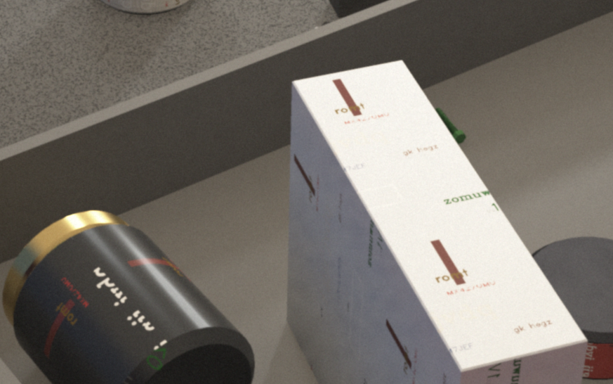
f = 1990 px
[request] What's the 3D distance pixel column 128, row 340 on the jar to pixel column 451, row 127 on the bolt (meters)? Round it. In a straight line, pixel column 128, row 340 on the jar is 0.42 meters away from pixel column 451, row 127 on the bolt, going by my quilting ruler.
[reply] 0.42 meters.
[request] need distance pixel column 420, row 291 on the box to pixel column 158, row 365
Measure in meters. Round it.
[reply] 0.19 meters.
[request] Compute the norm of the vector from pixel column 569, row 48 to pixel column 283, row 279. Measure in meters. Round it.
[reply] 0.37 meters.
